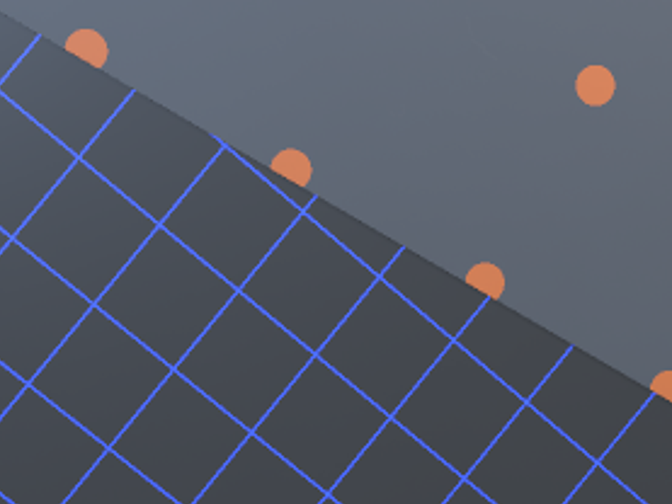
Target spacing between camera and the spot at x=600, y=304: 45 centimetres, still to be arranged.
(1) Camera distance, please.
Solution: 34 centimetres
